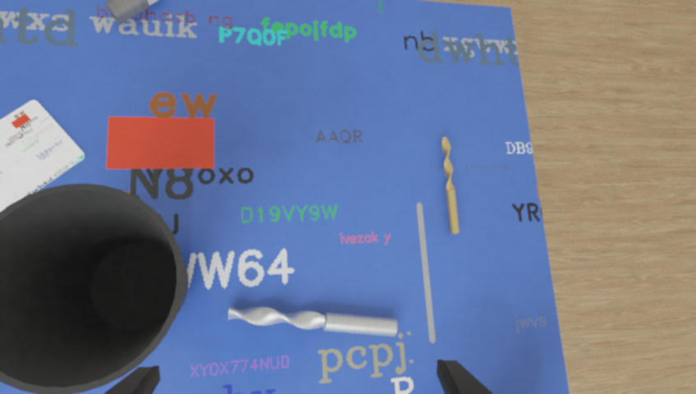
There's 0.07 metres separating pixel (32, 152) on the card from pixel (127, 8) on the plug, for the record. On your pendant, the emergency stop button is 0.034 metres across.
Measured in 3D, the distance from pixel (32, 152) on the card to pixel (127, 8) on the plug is 0.07 metres.
